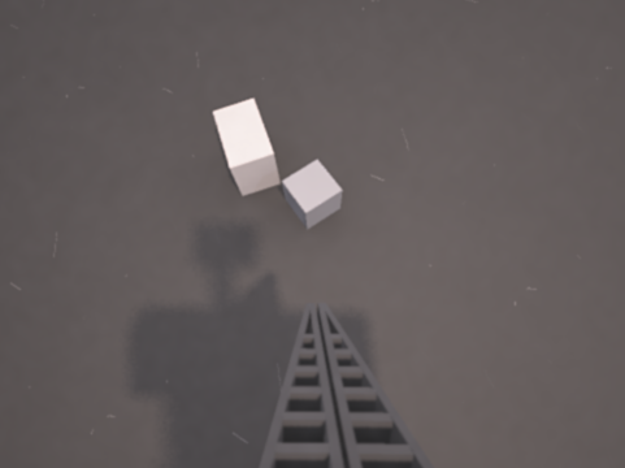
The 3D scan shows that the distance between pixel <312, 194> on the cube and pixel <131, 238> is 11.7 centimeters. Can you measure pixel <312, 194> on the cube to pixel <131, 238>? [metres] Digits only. 0.117
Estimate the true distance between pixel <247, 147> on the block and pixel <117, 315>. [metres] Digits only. 0.122
